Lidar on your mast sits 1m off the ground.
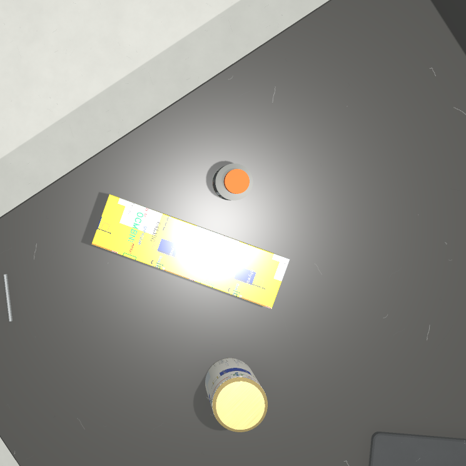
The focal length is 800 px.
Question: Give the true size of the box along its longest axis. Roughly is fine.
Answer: Roughly 0.24m.

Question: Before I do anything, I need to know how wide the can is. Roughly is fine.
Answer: Roughly 0.06m.

